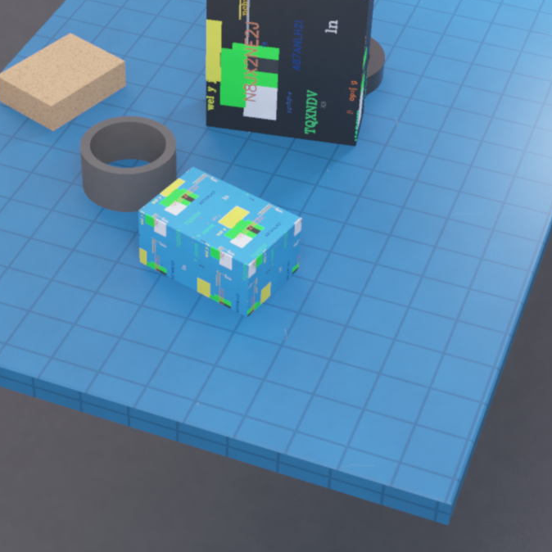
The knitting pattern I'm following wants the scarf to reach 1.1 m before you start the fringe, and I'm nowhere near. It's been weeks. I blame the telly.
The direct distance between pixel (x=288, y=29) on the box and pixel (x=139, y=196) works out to 0.22 m.
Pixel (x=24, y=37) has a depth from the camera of 3.07 m.
